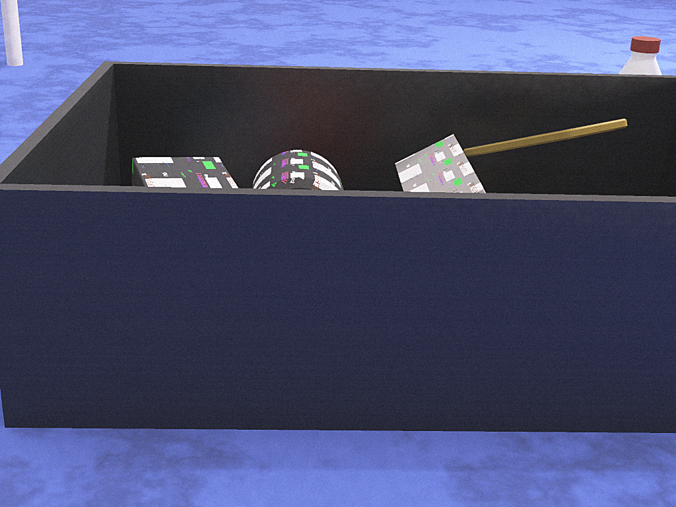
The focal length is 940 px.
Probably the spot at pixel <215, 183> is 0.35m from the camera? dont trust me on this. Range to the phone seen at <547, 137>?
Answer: 0.798m
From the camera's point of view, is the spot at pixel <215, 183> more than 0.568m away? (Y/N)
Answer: Y
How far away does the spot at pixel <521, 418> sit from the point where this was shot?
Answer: 0.646m
